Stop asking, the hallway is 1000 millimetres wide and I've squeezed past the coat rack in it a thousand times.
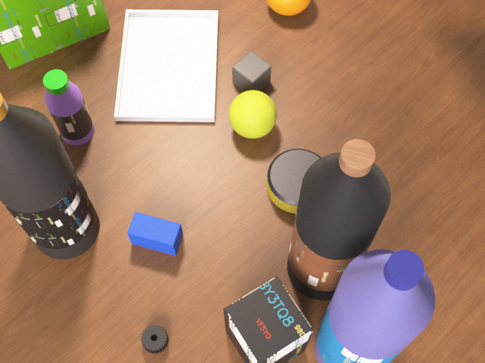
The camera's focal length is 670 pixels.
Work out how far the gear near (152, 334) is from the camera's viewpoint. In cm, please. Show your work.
Actual size ≈ 3.2 cm
Opposite edges: (142, 345), (167, 333)
Size in the image = √((167 - 142)² + (345 - 333)²) = 28 px
Distance = focal length · actual size / size in the image = 670 · 3.2 / 28 = 76.6 cm
